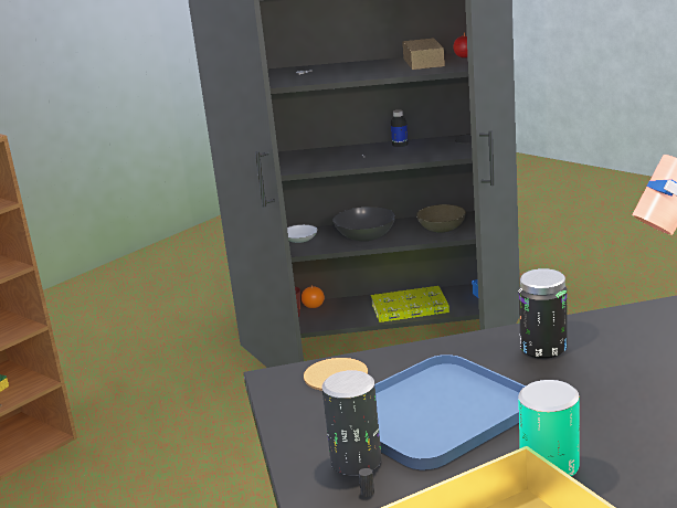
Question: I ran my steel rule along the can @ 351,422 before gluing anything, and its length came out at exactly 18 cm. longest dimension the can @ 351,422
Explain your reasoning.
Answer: Real size ≈ 18.0 cm (as stated)
There's nothing to calculate: the length is 18.0 cm.
